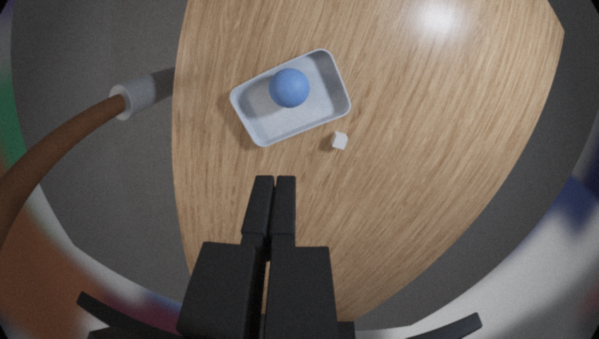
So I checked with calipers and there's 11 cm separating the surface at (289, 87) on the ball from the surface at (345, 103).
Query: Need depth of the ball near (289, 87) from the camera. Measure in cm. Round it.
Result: Approx. 26 cm.
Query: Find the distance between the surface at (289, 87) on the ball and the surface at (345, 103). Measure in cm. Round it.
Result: 11 cm.
